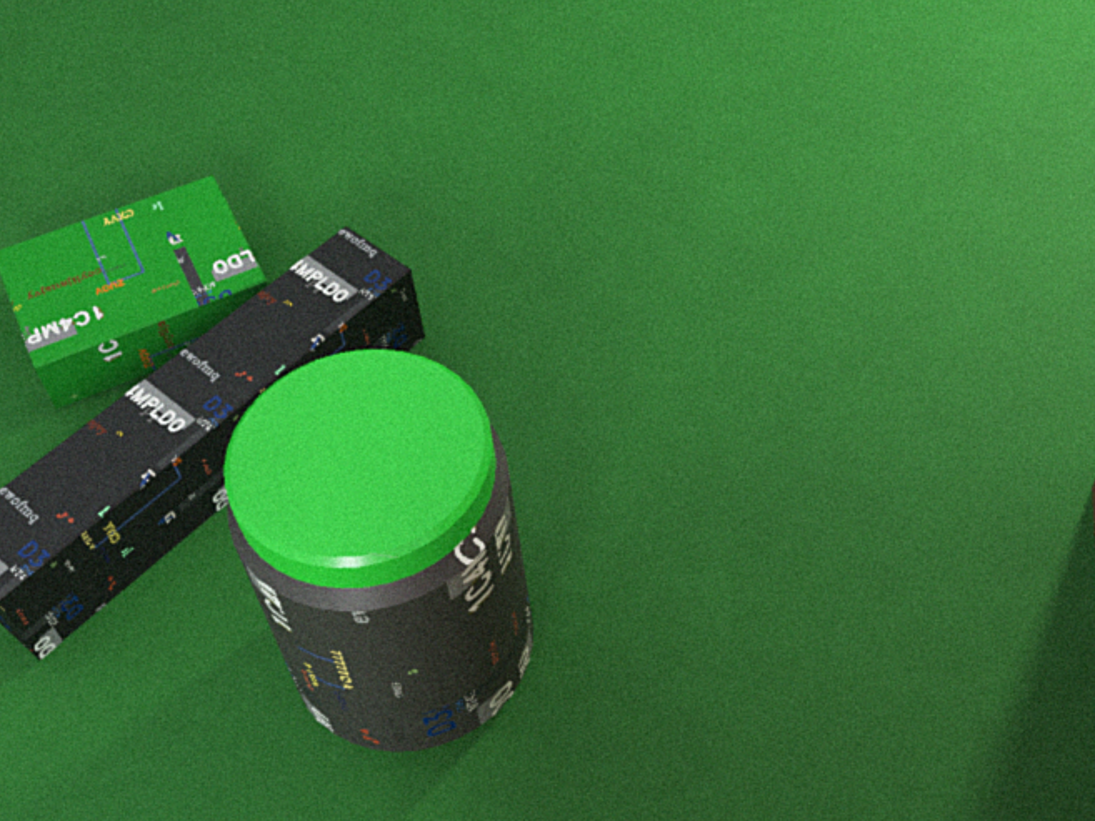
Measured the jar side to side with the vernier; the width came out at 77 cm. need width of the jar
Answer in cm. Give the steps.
77 cm can't be right, so I'll go by the picture.
Distance ≈ 44.3 cm
Endpoints: (247, 574), (516, 529)
Size in the image = √((516 - 247)² + (574 - 529)²) = 273 px
Focal length ≈ 1530 px
Real size = distance · size in the image / focal length = 44.3 · 273 / 1530 = 7.9 cm
